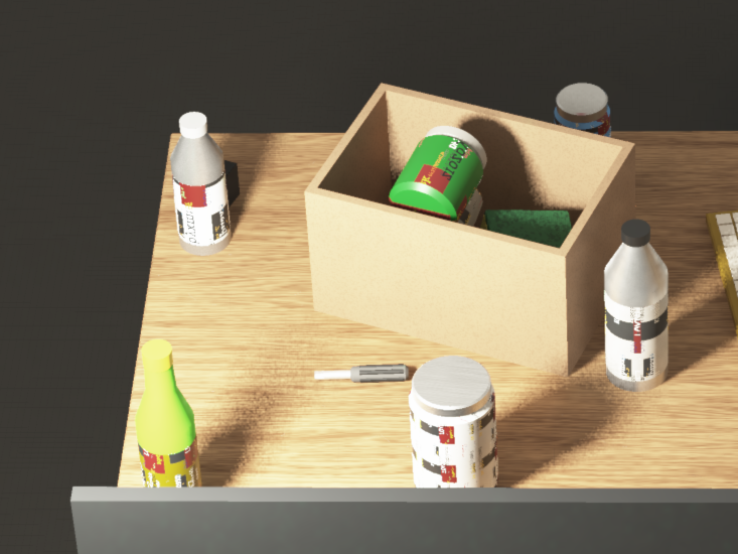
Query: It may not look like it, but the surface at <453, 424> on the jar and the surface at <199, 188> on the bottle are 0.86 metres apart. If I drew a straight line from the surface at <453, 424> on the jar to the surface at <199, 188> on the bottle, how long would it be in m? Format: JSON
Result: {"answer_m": 0.86}
